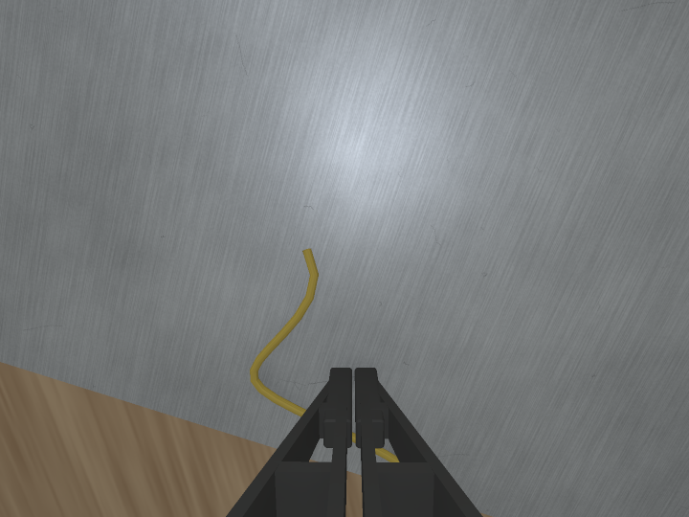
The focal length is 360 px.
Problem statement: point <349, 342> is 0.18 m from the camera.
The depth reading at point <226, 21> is 0.15 m.
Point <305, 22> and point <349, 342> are 0.15 m apart.
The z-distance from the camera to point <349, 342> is 0.18 m.
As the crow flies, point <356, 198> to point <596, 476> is 0.19 m.
